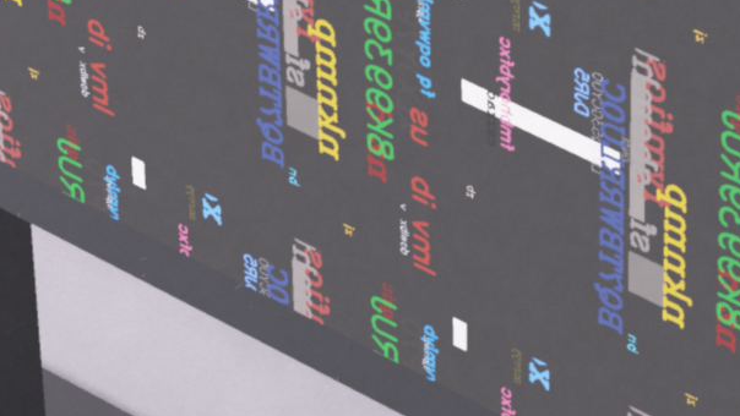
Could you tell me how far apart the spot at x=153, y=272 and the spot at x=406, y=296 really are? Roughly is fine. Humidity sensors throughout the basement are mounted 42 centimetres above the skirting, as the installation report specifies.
I get 6 centimetres.
